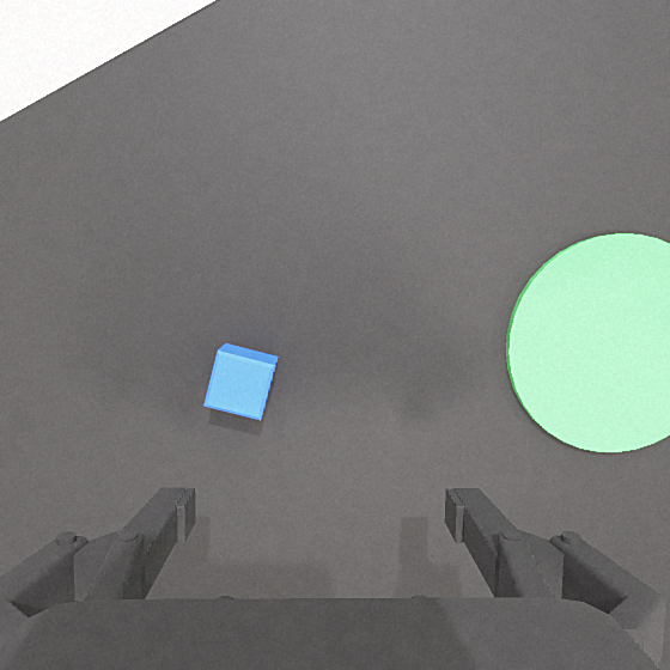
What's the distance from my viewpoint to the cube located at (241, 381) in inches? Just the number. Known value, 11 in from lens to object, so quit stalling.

11

